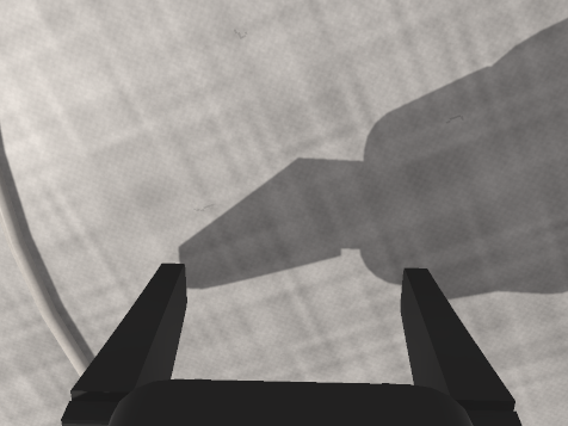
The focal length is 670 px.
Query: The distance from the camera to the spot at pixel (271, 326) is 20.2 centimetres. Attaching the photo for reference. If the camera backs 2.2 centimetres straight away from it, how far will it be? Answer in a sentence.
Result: That comes to 22.4 centimetres.
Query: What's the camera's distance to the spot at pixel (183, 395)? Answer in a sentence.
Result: The scene depth at the spot at pixel (183, 395) is 11.2 centimetres.
